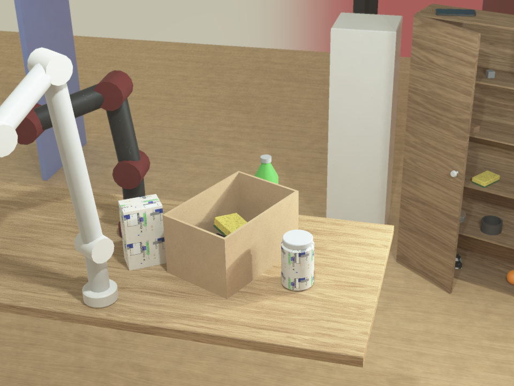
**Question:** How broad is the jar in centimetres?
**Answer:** about 8 cm

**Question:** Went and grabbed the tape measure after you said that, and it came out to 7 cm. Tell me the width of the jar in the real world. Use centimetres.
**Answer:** 7 cm

